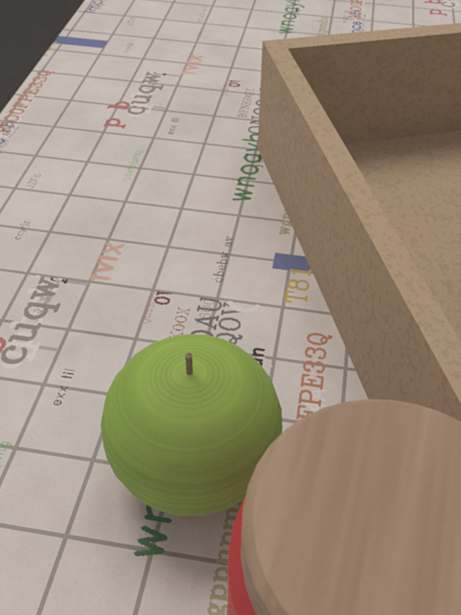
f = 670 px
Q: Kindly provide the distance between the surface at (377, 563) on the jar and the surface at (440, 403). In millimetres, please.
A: 136 mm
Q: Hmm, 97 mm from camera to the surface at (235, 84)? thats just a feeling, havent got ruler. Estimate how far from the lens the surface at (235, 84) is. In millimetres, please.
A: 526 mm
